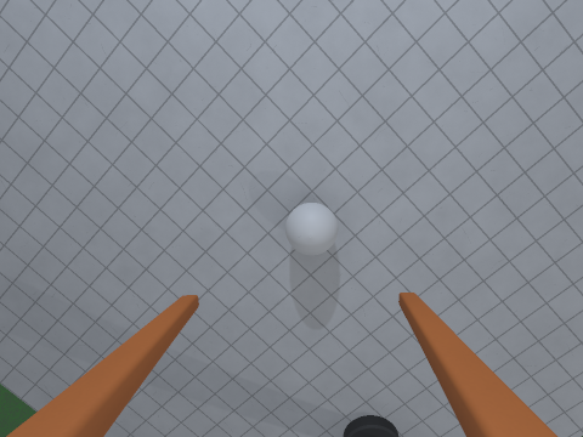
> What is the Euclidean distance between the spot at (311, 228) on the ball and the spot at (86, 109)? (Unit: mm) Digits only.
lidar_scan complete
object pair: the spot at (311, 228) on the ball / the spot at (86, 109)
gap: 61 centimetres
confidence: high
610
